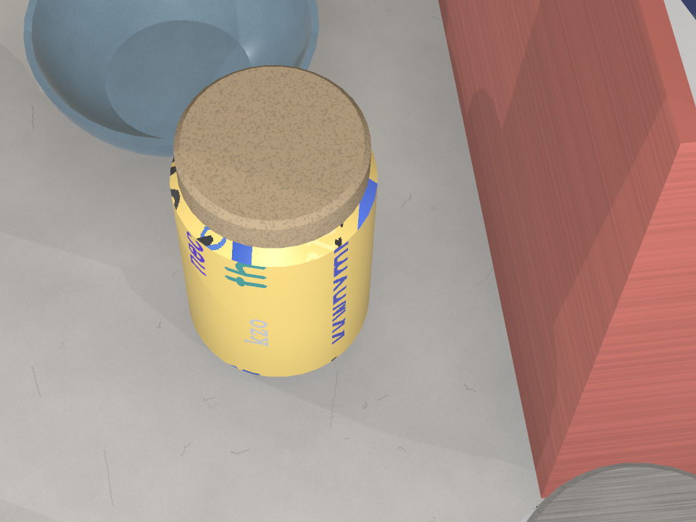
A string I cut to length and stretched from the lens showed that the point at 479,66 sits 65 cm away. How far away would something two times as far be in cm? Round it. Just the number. 130
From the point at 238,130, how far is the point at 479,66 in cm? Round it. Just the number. 15
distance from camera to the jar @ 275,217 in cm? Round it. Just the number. 53
